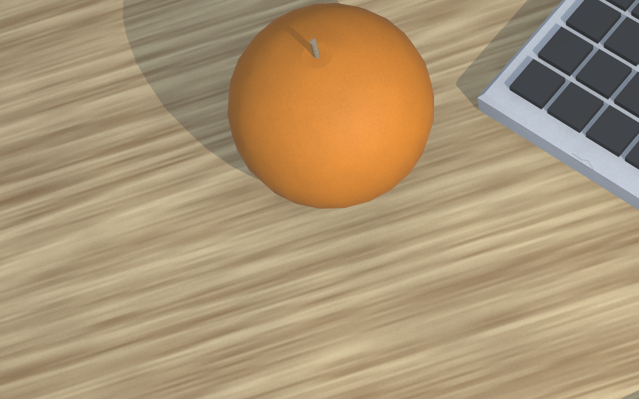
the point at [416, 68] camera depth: 750 mm
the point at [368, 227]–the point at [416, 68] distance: 73 mm
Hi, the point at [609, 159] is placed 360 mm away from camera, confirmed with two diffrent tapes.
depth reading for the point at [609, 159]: 360 mm
